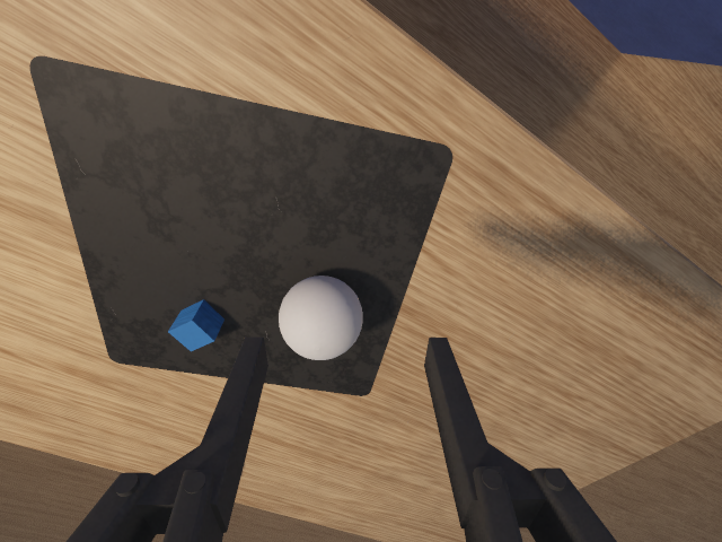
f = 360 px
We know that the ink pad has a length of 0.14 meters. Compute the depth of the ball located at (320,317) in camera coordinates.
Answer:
~0.28 meters
